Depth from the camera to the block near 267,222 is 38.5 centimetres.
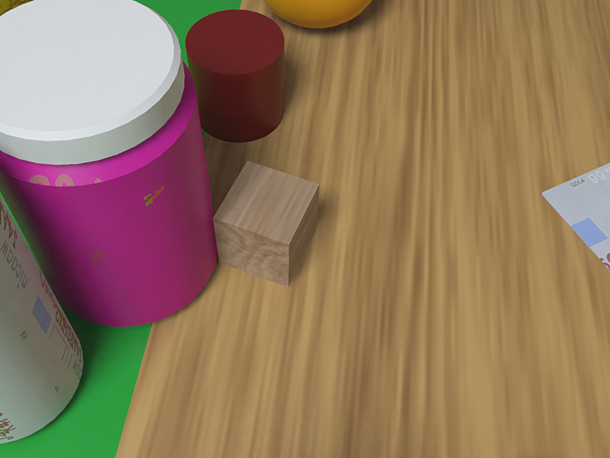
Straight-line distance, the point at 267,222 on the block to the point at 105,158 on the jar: 11.9 centimetres.
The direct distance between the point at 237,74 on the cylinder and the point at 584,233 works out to 24.5 centimetres.
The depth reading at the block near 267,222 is 38.5 centimetres.
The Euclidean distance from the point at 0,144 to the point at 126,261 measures 8.5 centimetres.
